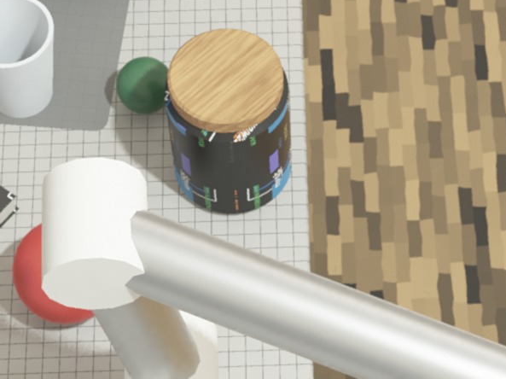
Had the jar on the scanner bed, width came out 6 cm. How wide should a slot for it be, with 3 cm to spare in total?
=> 9 cm
